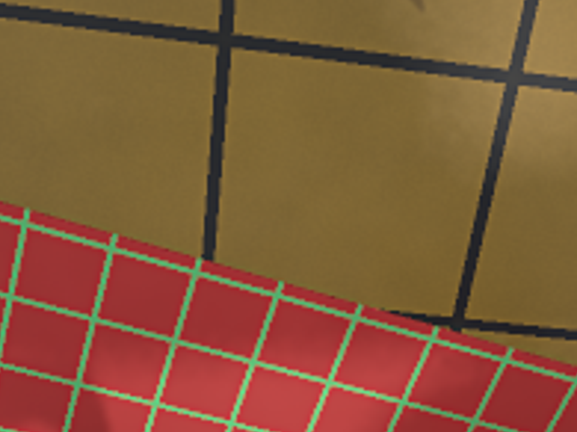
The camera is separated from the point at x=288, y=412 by 18.8 centimetres.
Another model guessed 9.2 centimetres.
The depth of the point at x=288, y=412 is 18.8 centimetres.
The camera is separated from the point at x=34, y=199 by 16.9 centimetres.
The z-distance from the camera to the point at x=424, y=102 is 15.7 centimetres.
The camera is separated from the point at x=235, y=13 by 15.2 centimetres.
